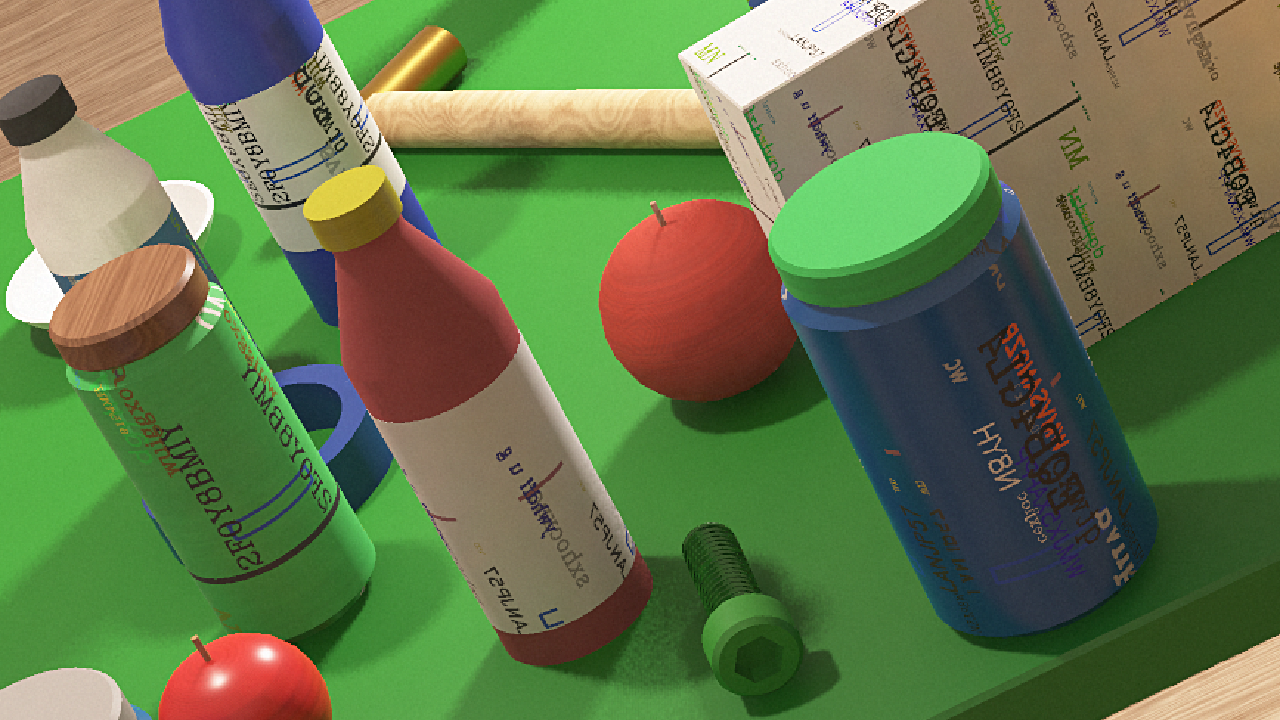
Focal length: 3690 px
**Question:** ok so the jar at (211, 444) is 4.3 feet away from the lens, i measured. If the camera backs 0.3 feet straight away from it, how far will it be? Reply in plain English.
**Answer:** Going by the figure you gave, it's 4.6 feet.

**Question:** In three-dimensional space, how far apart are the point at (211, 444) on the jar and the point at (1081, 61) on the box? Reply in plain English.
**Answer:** It comes to 1.1 feet.

